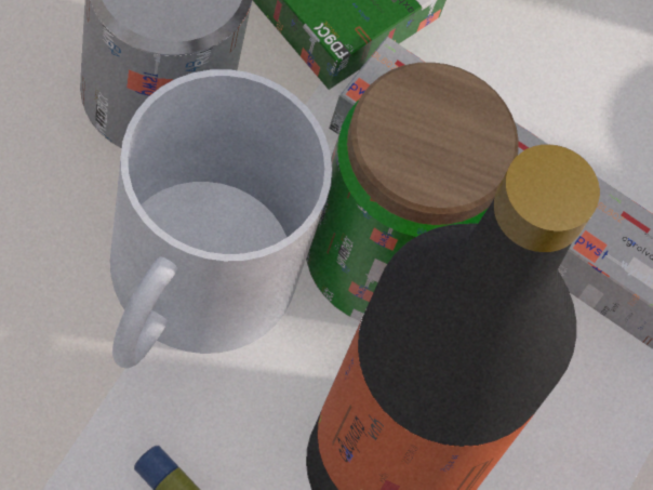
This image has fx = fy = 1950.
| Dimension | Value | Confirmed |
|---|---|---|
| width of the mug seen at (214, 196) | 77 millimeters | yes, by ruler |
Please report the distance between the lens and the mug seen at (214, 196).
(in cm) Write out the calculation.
True size = 7.7 cm (given)
Endpoints: (114, 212), (313, 233)
Size in the image = sqrt((313 - 114)^2 + (233 - 212)^2) = 200 px
Depth = focal length * true size / size in the image = 1950 * 7.7 / 200 = 75.1 cm
